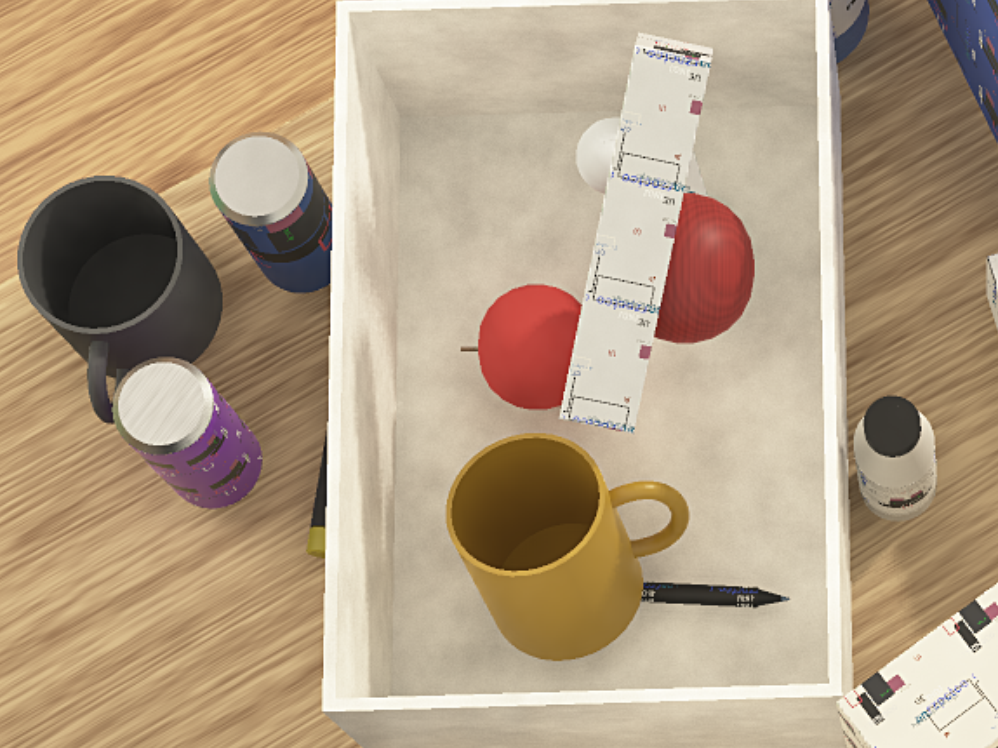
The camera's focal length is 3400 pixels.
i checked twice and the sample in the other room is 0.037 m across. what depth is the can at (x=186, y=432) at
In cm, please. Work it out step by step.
True size ≈ 5.1 cm
Opposite edges: (153, 467), (221, 399)
Size in the image = √((221 - 153)² + (467 - 399)²) = 96 px
Distance from the camera = focal length · true size / size in the image = 3400 · 5.1 / 96 = 180.6 cm
